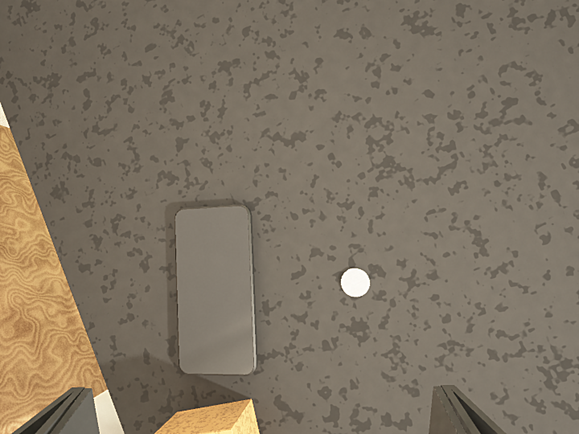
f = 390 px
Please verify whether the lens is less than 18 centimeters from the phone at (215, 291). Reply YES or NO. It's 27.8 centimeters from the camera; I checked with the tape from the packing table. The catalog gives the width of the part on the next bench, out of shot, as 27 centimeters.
NO
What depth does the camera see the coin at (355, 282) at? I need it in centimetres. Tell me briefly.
The depth is 26.5 centimeters.
